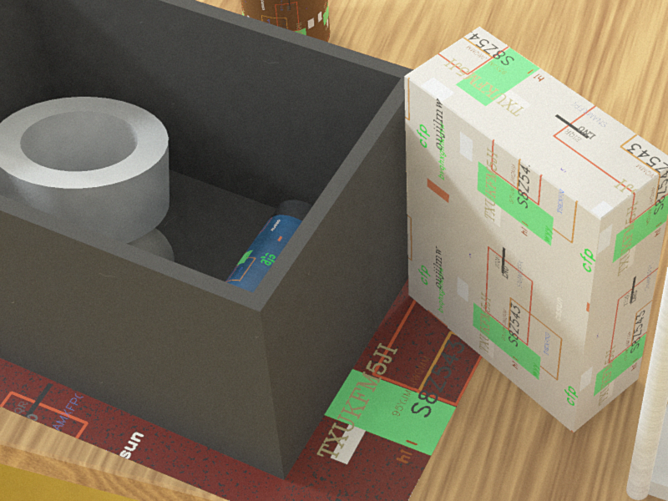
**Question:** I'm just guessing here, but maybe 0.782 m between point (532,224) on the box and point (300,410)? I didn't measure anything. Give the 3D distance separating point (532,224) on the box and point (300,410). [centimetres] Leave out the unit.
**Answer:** 18.6

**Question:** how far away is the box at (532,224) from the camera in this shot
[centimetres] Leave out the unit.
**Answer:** 84.6

